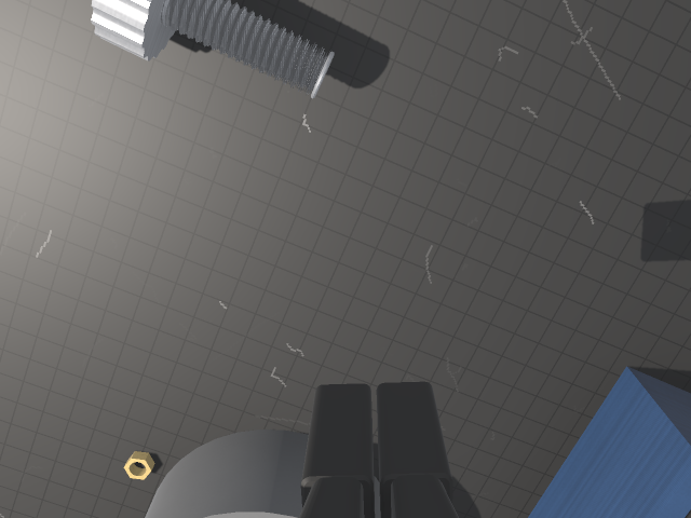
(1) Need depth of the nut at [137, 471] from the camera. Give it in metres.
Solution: The distance from the camera to the nut at [137, 471] is 0.27 meters.
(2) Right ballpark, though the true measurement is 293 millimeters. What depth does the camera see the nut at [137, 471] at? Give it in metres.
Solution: In camera coordinates, the nut at [137, 471] has a depth of 0.293 meters.
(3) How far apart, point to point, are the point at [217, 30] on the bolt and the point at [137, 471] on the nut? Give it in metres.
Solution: From the point at [217, 30] on the bolt to the point at [137, 471] on the nut it is 0.194 meters.
